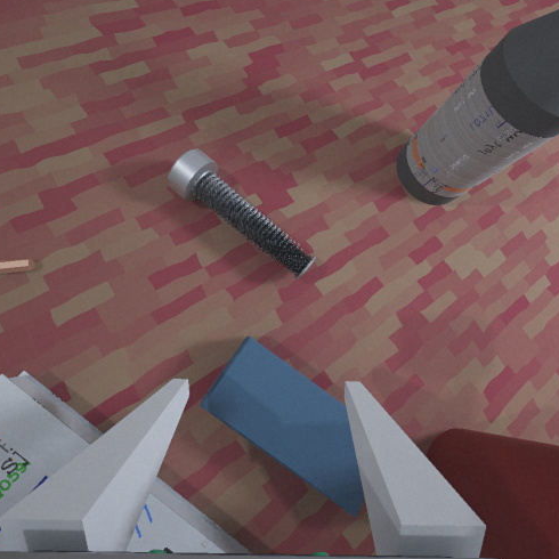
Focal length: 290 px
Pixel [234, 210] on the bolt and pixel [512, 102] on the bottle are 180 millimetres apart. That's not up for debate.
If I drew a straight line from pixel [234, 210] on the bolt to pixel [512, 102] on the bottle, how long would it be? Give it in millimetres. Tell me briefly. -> Based on your figure, 180 millimetres.
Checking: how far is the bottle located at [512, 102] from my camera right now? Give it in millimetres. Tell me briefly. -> That's 160 millimetres.
